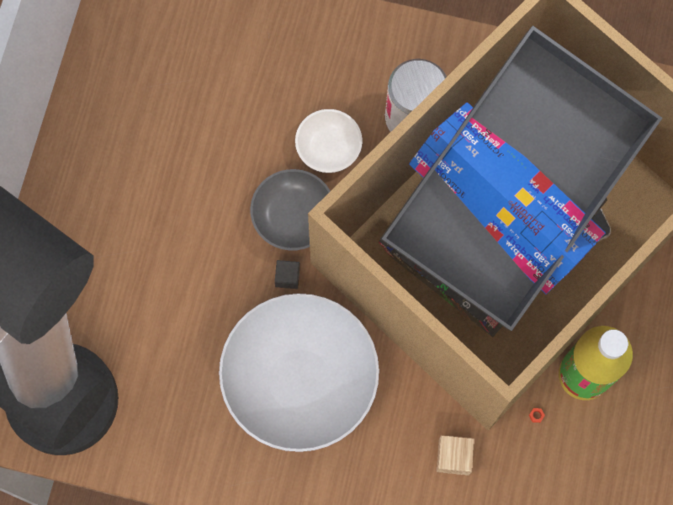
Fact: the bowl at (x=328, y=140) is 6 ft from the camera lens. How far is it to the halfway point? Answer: 3 ft
